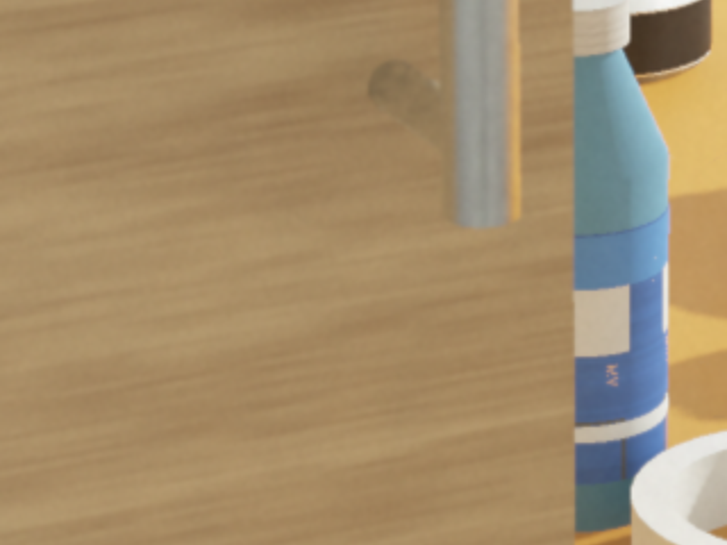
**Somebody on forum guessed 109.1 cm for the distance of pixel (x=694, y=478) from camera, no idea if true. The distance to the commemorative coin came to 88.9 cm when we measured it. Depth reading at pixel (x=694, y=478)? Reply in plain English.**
Relative to the camera, pixel (x=694, y=478) sits at a depth of 102.1 cm.

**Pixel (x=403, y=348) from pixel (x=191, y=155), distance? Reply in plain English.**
A string stretched from pixel (x=403, y=348) to pixel (x=191, y=155) would measure 4.8 cm.

